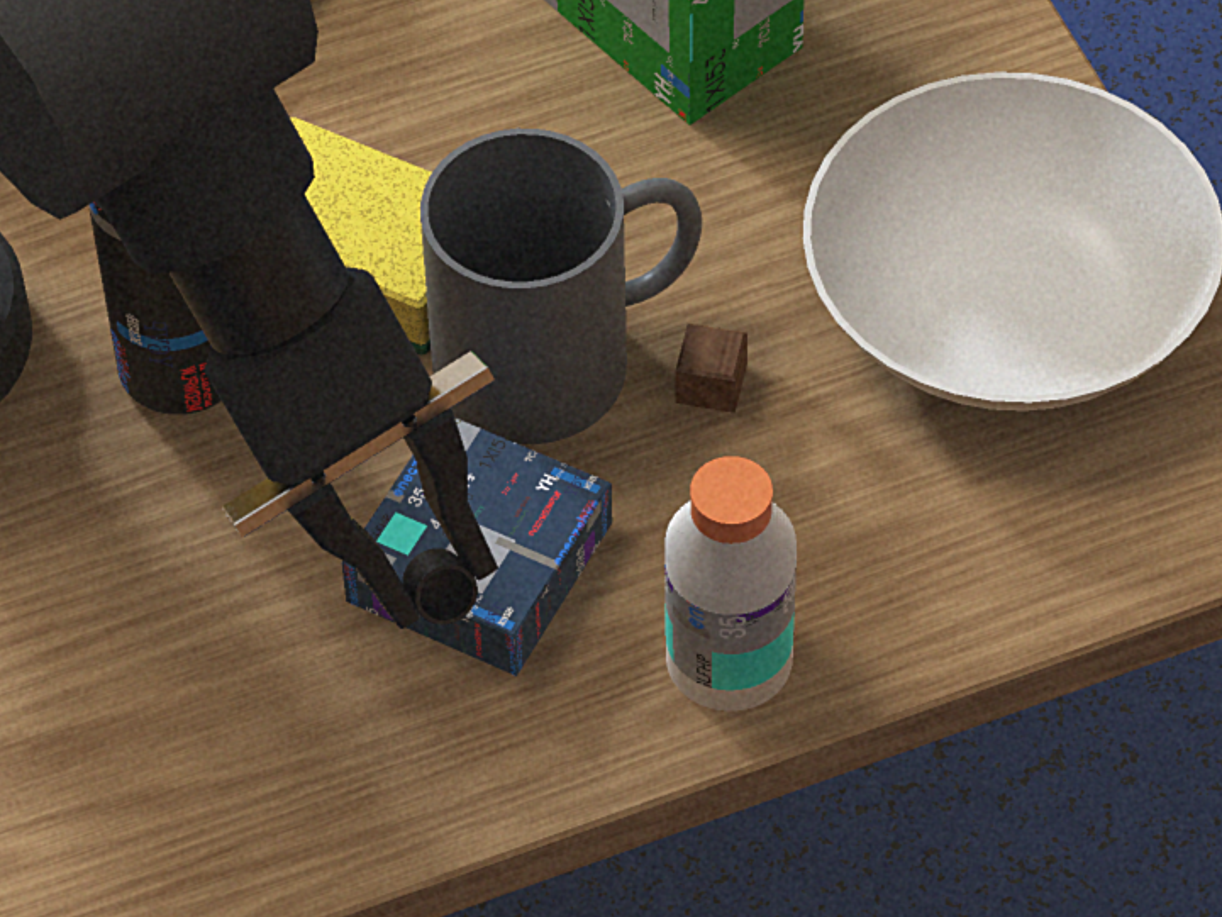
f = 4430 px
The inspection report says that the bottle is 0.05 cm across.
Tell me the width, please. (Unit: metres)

That 0.05 cm doesn't fit this picture. I'd estimate 0.05 m.

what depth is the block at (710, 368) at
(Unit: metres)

1.77 m

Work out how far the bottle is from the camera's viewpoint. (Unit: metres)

1.64 m

